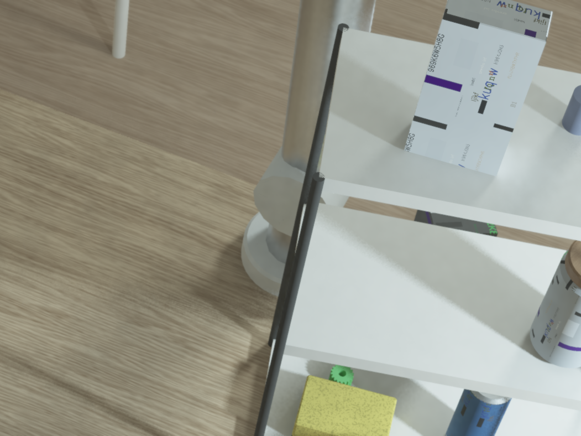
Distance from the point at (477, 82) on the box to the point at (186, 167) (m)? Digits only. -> 0.81
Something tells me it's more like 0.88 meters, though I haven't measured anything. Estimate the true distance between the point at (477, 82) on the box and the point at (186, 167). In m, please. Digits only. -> 0.81
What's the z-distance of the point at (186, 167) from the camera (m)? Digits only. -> 2.06
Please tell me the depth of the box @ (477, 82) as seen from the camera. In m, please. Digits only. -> 1.31
